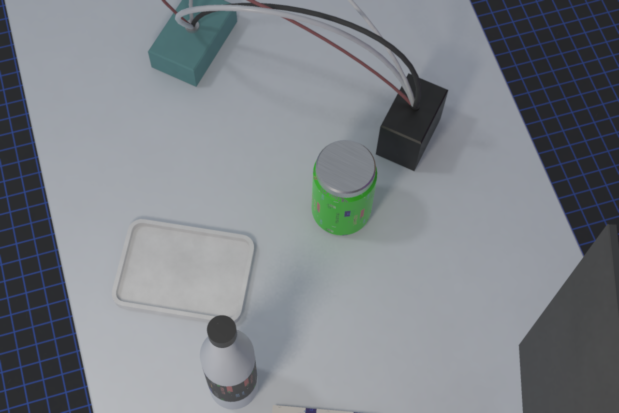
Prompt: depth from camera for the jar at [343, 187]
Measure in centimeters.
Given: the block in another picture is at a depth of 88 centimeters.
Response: 118.5

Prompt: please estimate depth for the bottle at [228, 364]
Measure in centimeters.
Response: 105.7

